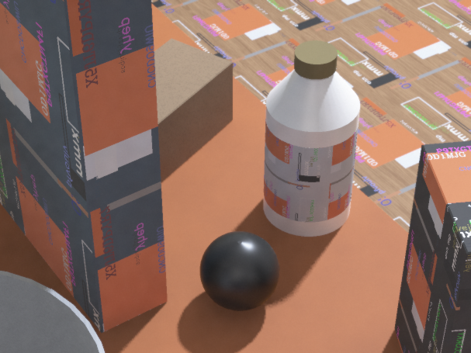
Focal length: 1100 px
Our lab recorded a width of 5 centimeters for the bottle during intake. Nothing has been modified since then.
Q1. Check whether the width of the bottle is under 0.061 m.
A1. yes

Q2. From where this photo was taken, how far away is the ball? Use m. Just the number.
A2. 0.575

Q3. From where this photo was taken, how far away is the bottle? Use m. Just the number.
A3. 0.6

